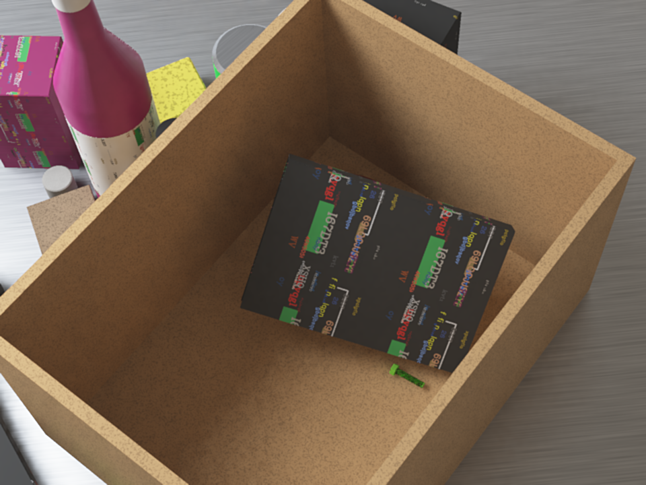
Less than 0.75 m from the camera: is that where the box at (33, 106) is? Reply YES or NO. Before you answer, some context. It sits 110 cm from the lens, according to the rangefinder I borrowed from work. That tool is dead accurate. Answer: NO.
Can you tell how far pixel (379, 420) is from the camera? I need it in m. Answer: 1.052 m.
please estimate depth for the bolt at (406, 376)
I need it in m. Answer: 1.064 m.
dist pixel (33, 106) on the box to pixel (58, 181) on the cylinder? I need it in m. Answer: 0.091 m.
